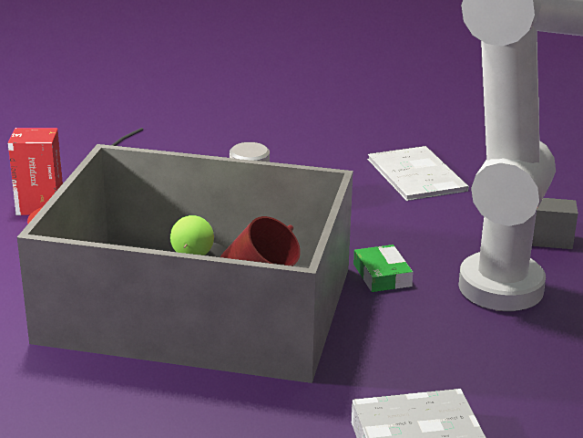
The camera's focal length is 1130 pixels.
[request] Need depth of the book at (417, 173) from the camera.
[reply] Somewhere near 2.03 metres.
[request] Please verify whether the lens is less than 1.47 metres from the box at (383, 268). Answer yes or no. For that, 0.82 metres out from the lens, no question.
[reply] yes
